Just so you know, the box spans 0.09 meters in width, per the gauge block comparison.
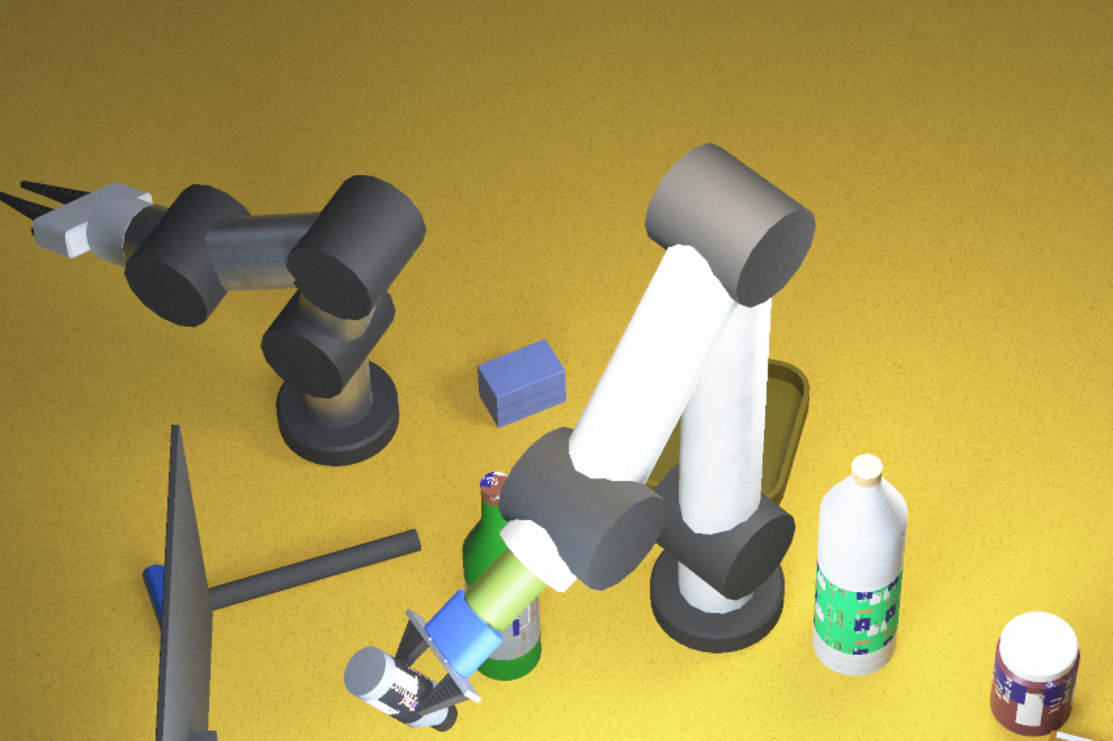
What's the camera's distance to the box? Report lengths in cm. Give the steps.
True size: about 9.0 cm (your figure)
Edges: (482, 399), (561, 367)
Size in pixels = sqrt((561 - 482)^2 + (399 - 367)^2) = 85 px
Focal length: about 3770 px
Depth = focal length * true size / size in pixels = 3770 * 9.0 / 85 = 399.2 cm
